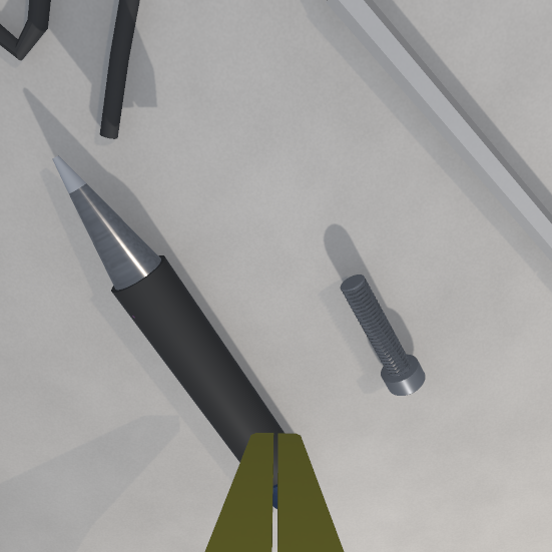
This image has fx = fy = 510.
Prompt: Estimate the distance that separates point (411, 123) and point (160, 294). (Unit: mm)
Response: 80 millimeters

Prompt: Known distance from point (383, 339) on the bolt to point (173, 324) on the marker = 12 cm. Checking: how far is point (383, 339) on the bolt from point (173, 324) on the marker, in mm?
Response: 120 millimeters

